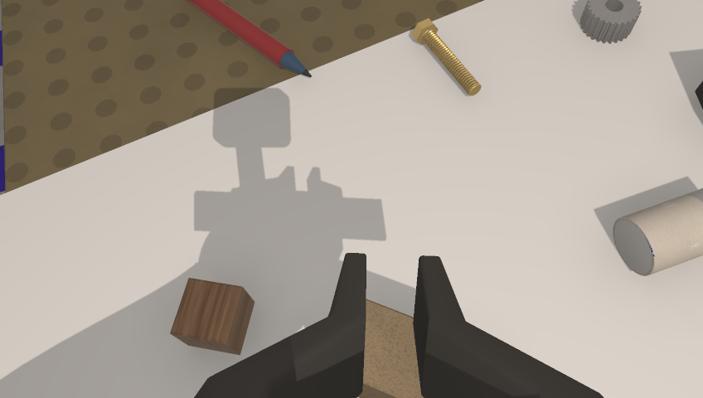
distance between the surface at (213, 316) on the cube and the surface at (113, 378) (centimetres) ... 7.3
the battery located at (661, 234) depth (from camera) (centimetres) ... 27.7
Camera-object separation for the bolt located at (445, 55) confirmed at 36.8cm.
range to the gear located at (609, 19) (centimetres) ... 36.3
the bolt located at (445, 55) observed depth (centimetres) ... 36.8
